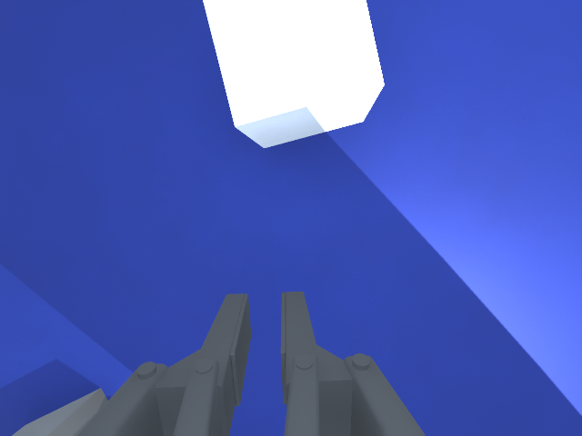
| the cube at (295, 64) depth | 90 millimeters |
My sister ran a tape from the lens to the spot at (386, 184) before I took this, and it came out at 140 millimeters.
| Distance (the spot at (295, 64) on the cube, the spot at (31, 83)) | 152 millimeters |
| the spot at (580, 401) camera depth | 139 millimeters |
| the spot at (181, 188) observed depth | 151 millimeters |
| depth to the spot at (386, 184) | 140 millimeters |
